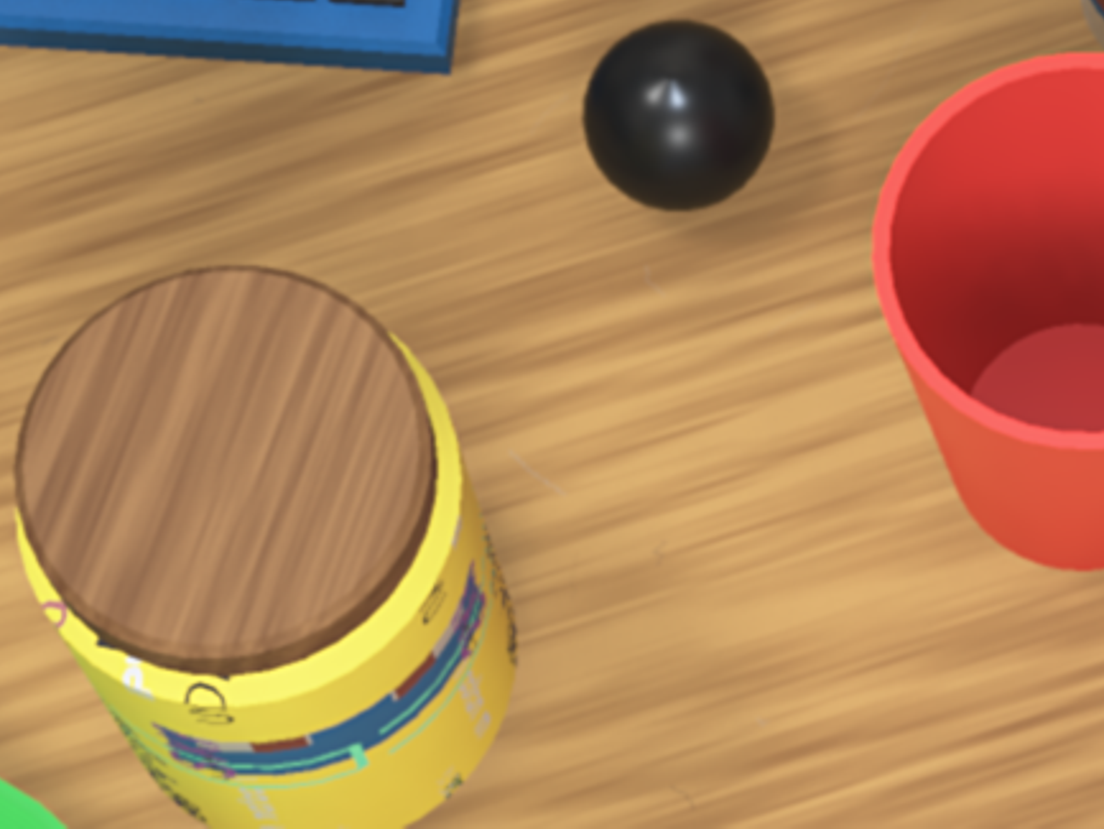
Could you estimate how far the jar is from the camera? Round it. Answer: Roughly 84 centimeters
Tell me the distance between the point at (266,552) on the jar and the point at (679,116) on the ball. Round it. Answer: Roughly 16 centimeters
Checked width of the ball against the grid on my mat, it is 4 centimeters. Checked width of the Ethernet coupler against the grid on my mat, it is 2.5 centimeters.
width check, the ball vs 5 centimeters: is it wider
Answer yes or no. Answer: No
